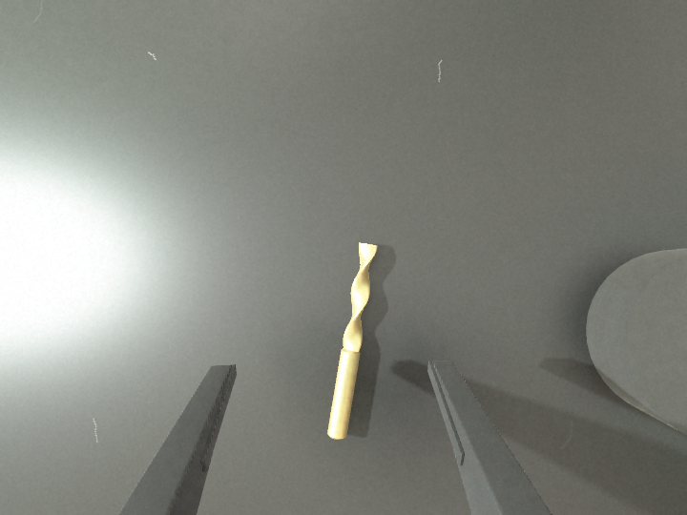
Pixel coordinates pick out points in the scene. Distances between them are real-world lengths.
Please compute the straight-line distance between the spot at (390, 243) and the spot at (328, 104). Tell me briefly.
Straight line: 6.5 cm.
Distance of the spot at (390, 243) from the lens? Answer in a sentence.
The depth is 17.3 cm.
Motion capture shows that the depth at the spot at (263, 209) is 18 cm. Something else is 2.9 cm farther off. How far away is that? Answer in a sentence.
It works out to 20.9 cm.
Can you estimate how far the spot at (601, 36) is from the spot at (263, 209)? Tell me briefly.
Straight line: 15.2 cm.
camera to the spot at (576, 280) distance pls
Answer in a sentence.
It's 16.4 cm away.
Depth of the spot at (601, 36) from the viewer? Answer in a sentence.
The camera is 16.6 cm from the spot at (601, 36).
